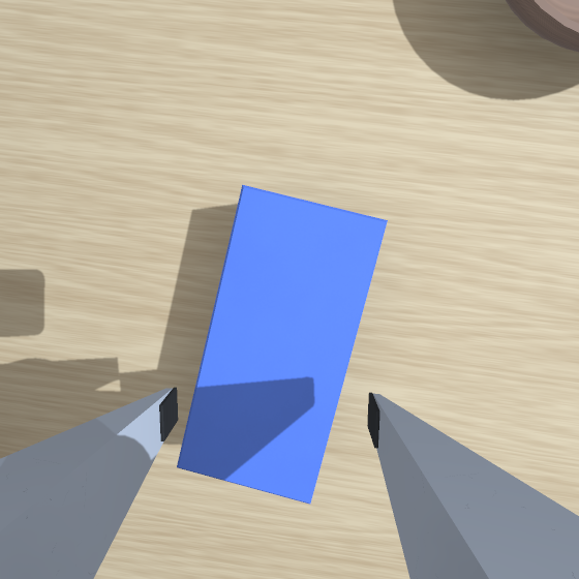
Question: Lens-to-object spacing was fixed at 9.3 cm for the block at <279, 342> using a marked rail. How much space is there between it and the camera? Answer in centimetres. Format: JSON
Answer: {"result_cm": 9.3}

